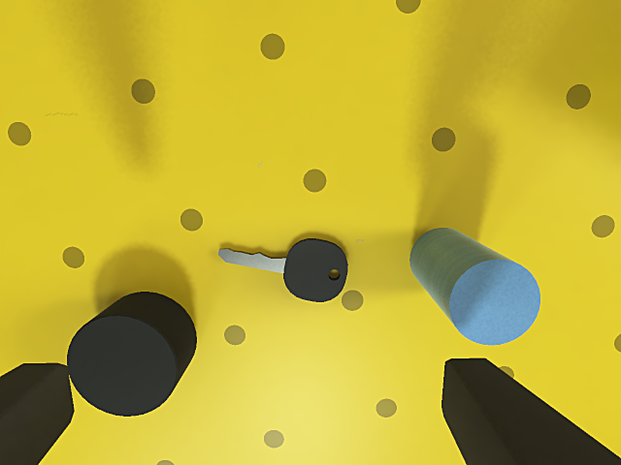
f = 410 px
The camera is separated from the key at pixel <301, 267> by 14 cm.
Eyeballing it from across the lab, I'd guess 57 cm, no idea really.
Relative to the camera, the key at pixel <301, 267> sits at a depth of 14 cm.
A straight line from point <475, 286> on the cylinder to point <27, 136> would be 15 cm long.
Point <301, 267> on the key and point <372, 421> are 7 cm apart.
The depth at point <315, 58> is 13 cm.
